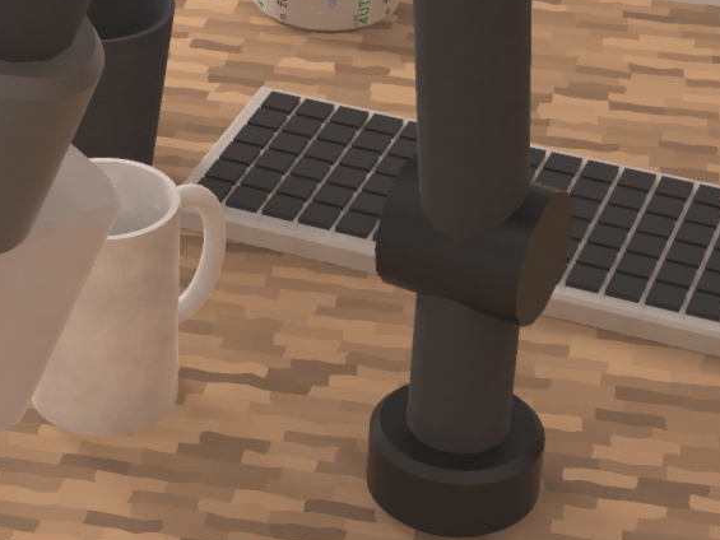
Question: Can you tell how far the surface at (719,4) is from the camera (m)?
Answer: 1.709 metres

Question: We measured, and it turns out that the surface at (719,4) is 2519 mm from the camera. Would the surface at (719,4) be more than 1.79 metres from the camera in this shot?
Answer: Yes

